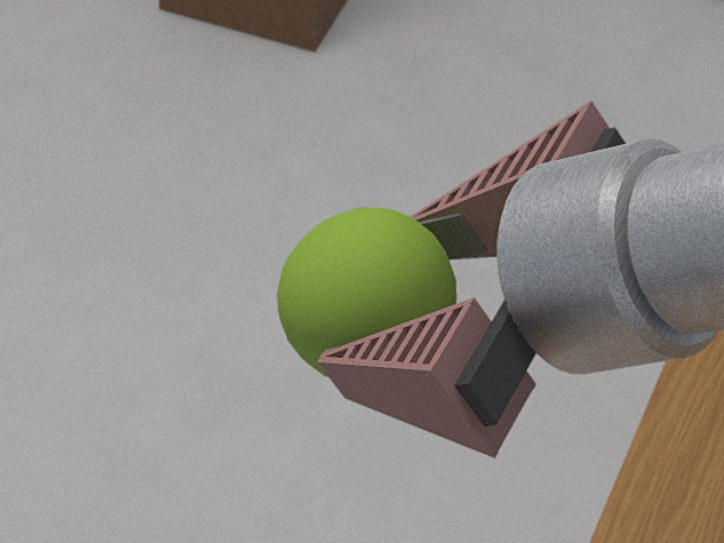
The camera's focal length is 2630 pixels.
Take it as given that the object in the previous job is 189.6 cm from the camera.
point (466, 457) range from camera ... 224.3 cm
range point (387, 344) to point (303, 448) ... 138.5 cm
